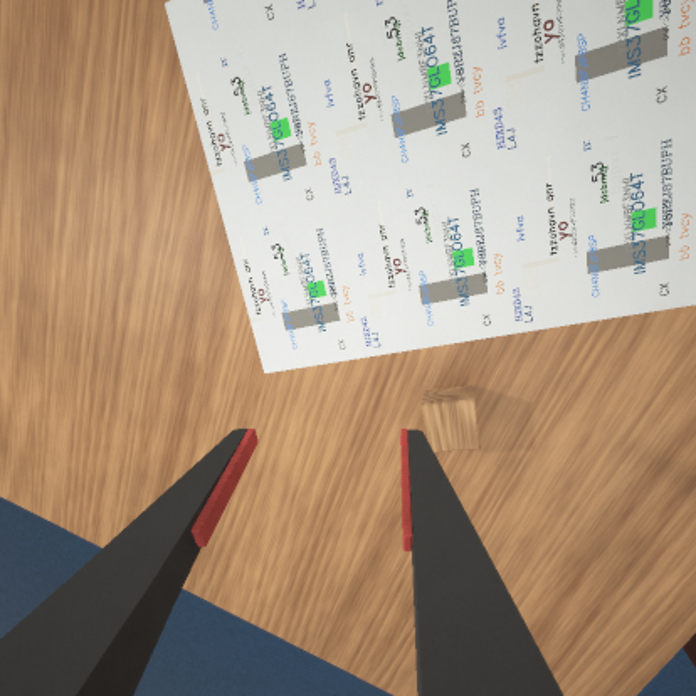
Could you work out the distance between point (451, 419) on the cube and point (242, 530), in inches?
7.7 in
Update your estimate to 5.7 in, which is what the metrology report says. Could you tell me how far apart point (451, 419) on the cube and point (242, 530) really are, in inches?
5.7 in
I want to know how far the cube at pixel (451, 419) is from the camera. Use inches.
5.5 in
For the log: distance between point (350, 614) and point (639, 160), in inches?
10 in
